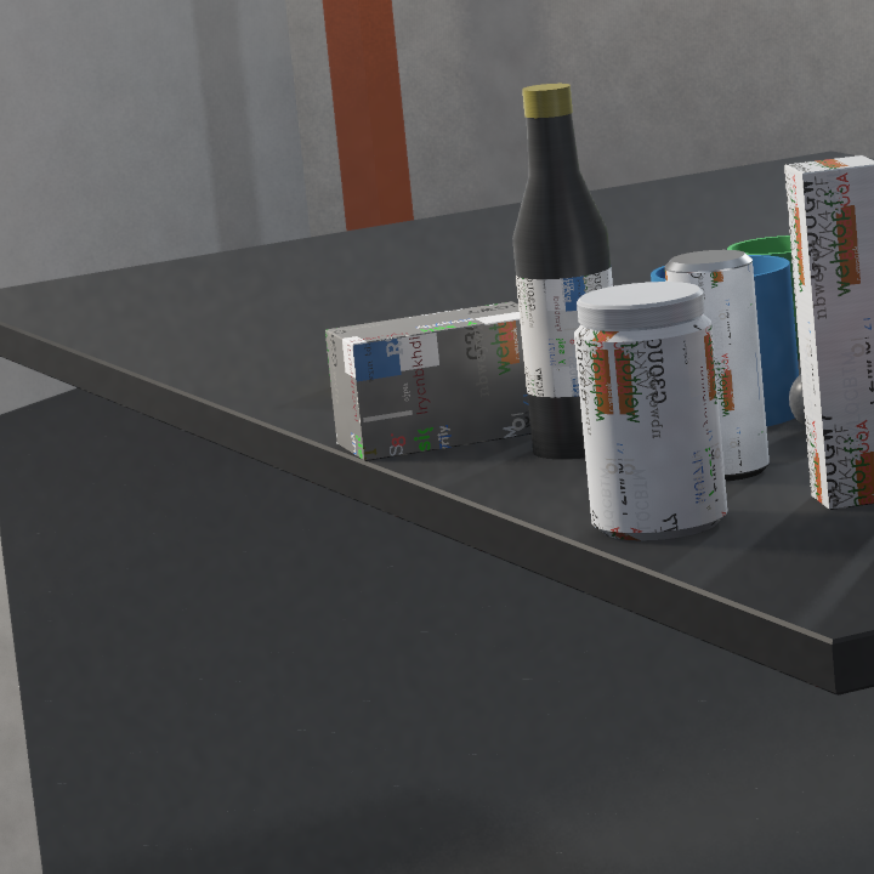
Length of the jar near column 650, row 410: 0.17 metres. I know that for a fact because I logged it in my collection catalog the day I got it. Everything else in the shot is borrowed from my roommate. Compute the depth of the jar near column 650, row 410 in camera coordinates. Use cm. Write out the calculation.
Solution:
Actual size ≈ 17.0 cm, as given
Edge pixels: (638, 283), (661, 539)
Size in the image = √((661 − 638)² + (539 − 283)²) = 257 px
Focal length ≈ 4080 px
Depth = focal length × actual size / size in the image = 4080 × 17.0 / 257 = 269.9 cm
